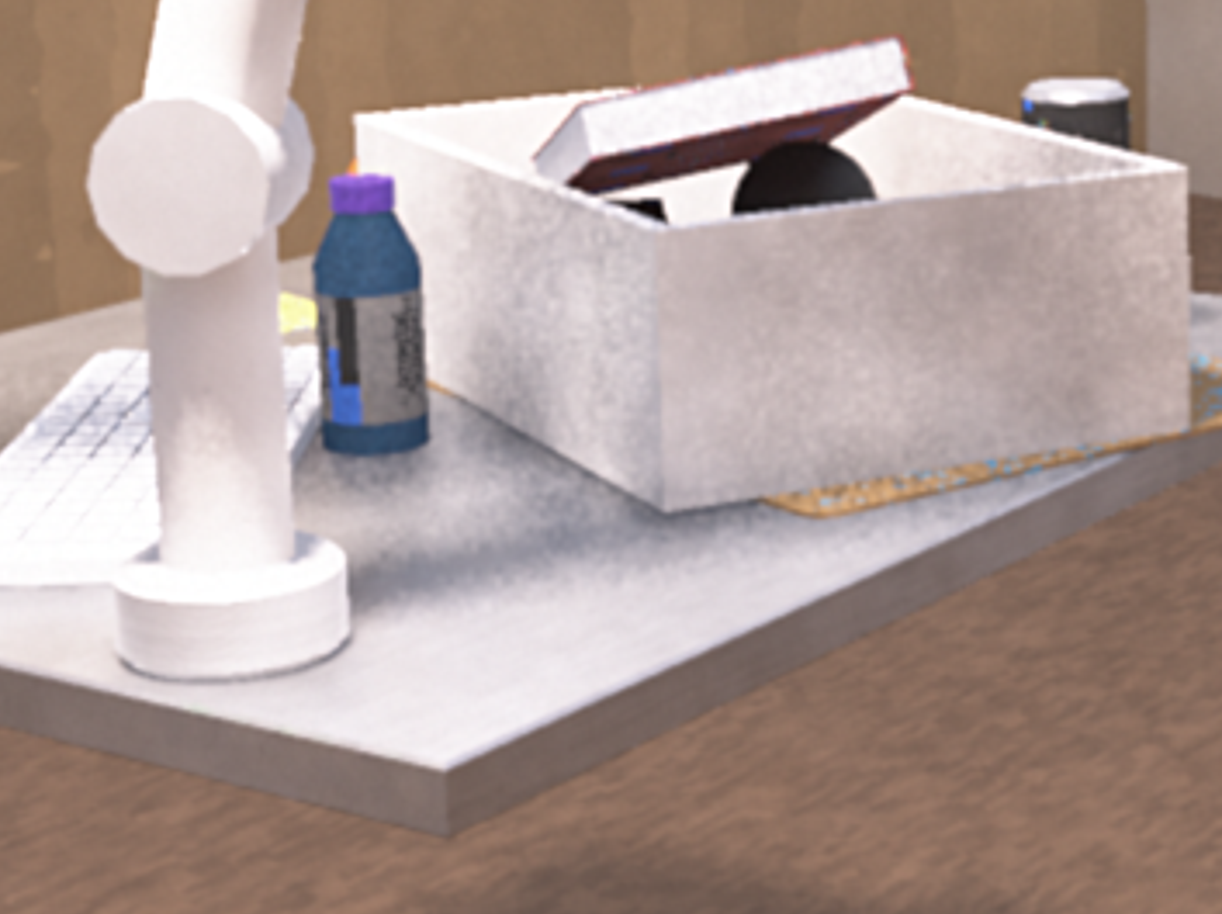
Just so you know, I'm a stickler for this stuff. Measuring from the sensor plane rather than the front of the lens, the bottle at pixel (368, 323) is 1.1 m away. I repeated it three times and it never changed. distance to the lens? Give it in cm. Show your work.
Depth = 110.0 cm (as stated)
So the depth is 110.0 cm.
